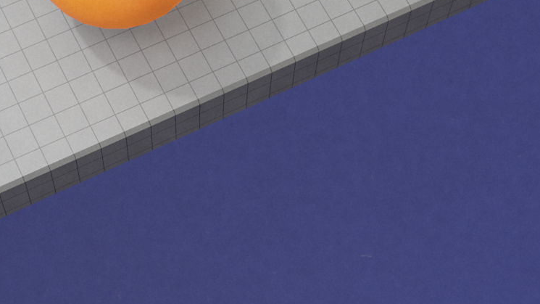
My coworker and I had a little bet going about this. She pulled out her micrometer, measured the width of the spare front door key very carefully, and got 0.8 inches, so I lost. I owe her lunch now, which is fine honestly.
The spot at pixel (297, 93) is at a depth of 58.1 inches.
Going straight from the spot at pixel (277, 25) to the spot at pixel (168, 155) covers 32.2 inches.
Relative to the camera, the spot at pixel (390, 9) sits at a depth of 25 inches.
